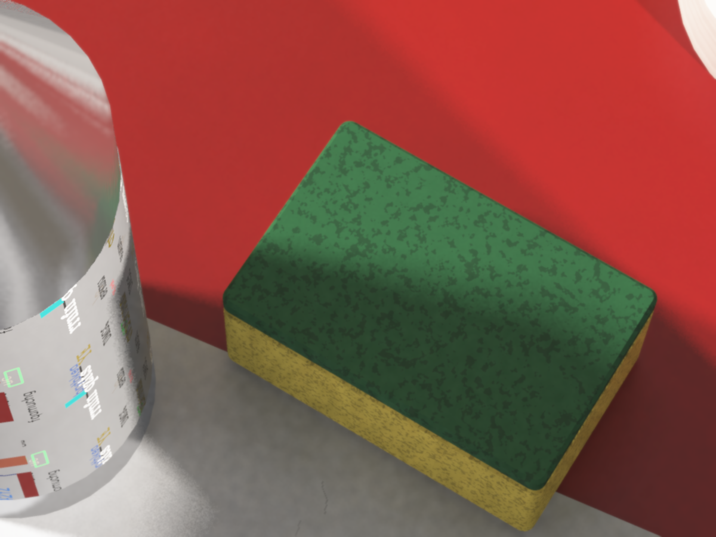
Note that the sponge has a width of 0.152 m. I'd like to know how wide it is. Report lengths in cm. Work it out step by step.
Physical size ≈ 15.2 cm (given)
No estimate is needed, so the answer is 15.2 cm.
